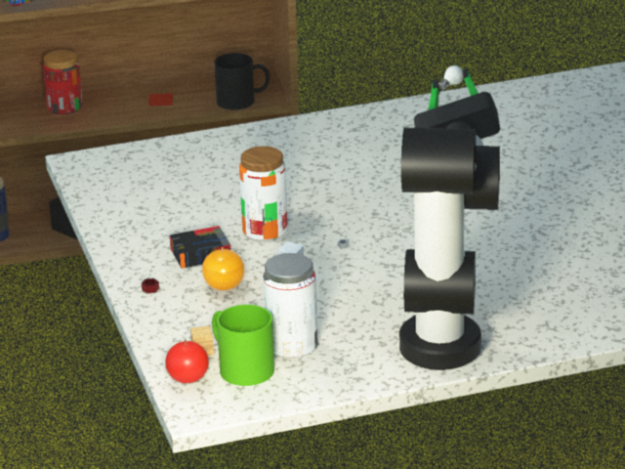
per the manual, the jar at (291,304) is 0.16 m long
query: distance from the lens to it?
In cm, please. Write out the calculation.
Actual span = 16.0 cm (as stated)
Edges: (288, 253), (291, 356)
Span in pixels = √((291 − 288)² + (356 − 253)²) = 103 px
Focal length ≈ 2290 px
Depth = focal length × actual span ÷ span in pixels = 2290 × 16.0 ÷ 103 = 355.7 cm
